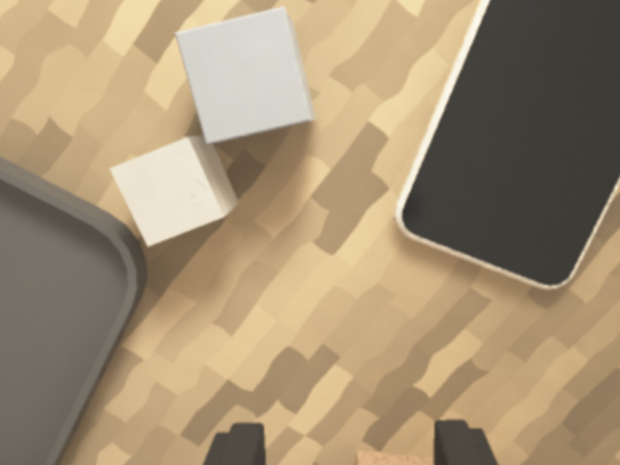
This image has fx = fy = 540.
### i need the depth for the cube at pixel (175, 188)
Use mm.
The camera is 192 mm from the cube at pixel (175, 188).

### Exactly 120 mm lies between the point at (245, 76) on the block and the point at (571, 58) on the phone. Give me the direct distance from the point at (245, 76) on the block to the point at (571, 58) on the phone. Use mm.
According to the information above, 120 mm.

